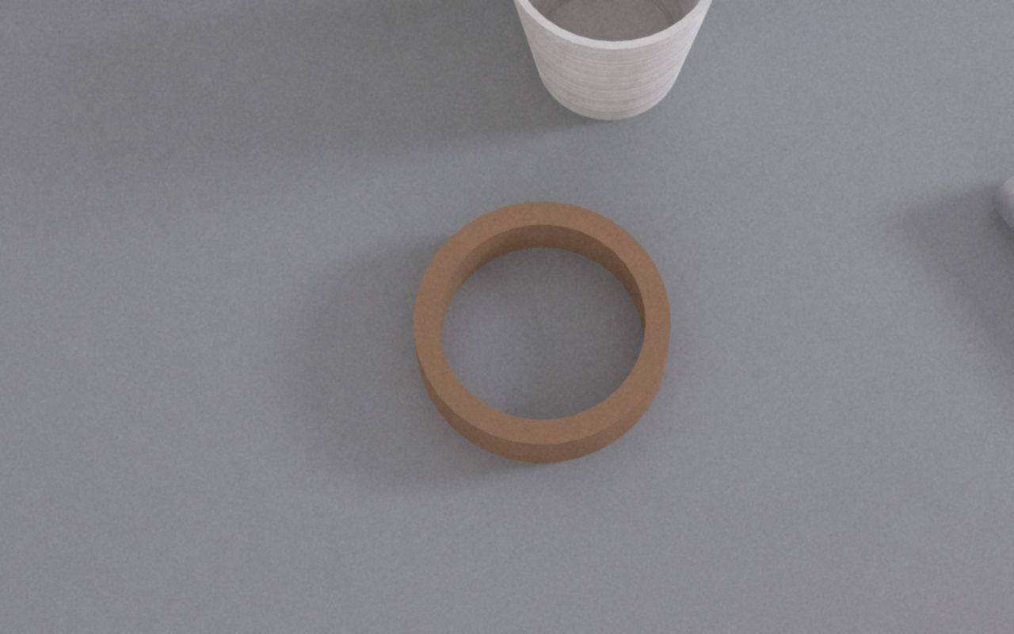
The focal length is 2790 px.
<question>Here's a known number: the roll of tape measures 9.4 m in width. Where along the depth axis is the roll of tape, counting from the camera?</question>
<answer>104.5 centimetres</answer>
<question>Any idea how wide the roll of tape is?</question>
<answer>Roughly 9.4 centimetres. The 9.4 m figure must have the wrong number or unit.</answer>
